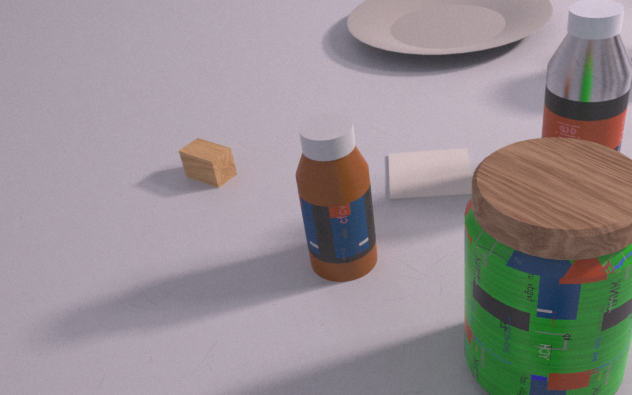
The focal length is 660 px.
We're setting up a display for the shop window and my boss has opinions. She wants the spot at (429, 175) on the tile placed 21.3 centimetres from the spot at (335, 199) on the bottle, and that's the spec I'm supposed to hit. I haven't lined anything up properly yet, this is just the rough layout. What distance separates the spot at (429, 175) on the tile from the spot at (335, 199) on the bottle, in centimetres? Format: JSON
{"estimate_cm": 13.4}
